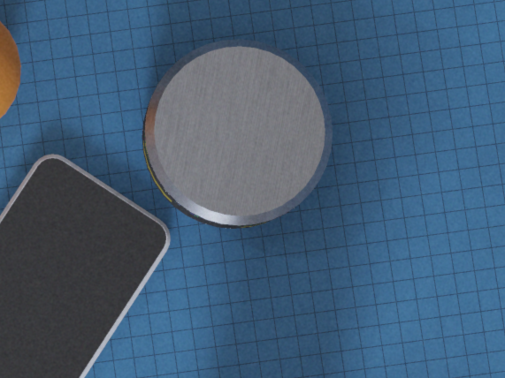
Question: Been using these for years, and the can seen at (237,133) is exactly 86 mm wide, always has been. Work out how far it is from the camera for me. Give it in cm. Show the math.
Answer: Physical span = 8.6 cm (from the question)
Endpoints: (169, 201), (304, 66)
Span in pixels = sqrt((304 - 169)^2 + (201 - 66)^2) = 191 px
Focal length: about 1700 px
Distance = focal length * physical span / span in pixels = 1700 * 8.6 / 191 = 76.5 cm
